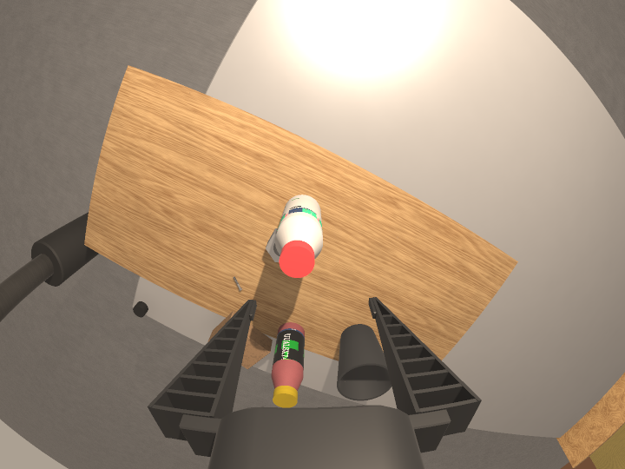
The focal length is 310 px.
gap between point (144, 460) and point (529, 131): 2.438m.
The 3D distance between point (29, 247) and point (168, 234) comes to 1.139m.
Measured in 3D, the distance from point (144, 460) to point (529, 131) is 2.438m.
